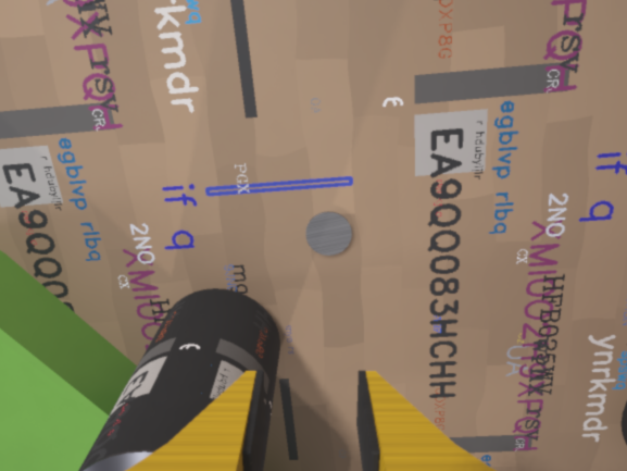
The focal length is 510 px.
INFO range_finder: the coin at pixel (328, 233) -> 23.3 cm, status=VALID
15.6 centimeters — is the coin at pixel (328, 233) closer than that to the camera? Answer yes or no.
No
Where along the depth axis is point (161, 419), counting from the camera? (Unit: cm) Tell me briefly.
The distance from the camera to point (161, 419) is 15.9 centimeters.
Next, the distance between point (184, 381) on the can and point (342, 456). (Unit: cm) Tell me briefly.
As the crow flies, point (184, 381) on the can to point (342, 456) is 14.3 centimeters.
